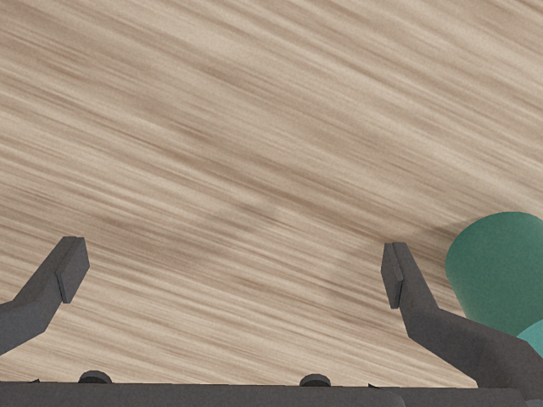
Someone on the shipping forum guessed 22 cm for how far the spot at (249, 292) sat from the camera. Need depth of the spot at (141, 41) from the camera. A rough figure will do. about 15 cm
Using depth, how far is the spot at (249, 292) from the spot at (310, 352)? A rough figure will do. about 4 cm
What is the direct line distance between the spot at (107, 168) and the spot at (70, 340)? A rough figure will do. about 8 cm
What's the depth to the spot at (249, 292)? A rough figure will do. about 19 cm
